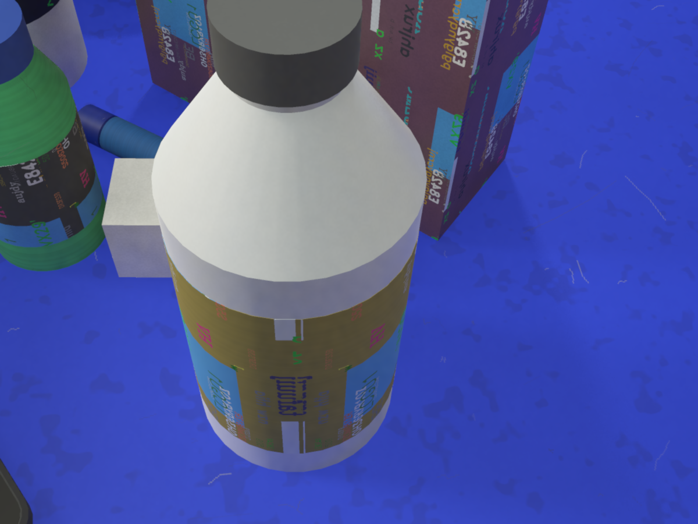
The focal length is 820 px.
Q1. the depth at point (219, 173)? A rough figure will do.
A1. Roughly 17cm.

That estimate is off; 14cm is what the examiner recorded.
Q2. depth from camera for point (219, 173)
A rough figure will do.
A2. 14cm.

